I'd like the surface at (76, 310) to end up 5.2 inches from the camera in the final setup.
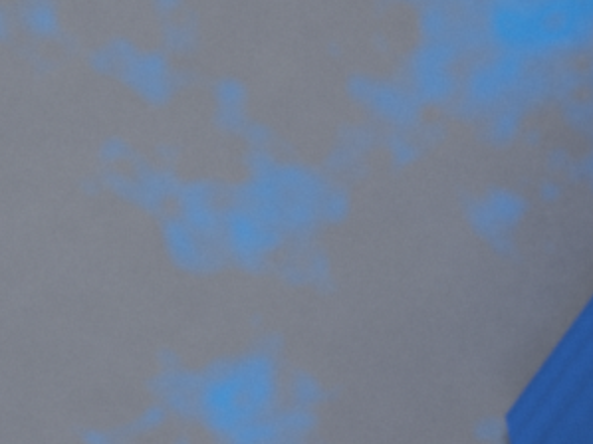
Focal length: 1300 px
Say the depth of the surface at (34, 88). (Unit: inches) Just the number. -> 4.4
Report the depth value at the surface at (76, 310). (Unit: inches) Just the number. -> 4.8
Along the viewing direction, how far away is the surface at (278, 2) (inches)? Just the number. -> 4.2
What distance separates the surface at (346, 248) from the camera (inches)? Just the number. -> 4.6
